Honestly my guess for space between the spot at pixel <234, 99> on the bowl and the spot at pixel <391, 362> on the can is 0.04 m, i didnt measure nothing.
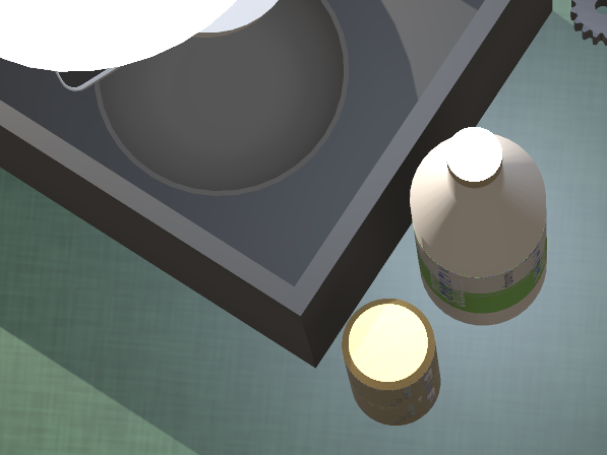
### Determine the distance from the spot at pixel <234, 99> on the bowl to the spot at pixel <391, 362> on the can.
about 0.24 m

